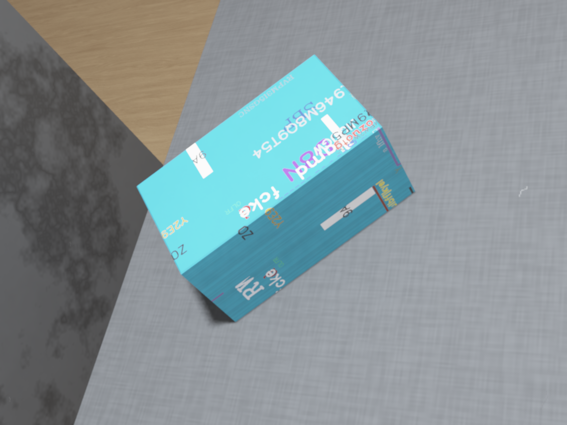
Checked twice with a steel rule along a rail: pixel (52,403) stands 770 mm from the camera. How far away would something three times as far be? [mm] 2310 mm.
